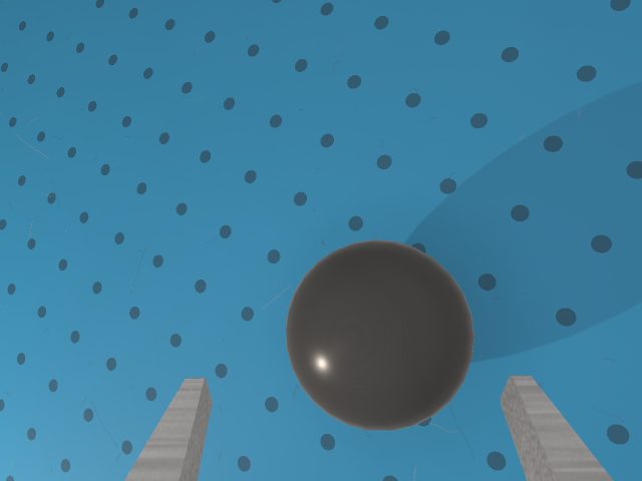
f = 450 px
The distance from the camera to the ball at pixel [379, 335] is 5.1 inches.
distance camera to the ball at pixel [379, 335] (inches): 5.1
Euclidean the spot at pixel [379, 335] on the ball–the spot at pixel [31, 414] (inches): 9.3
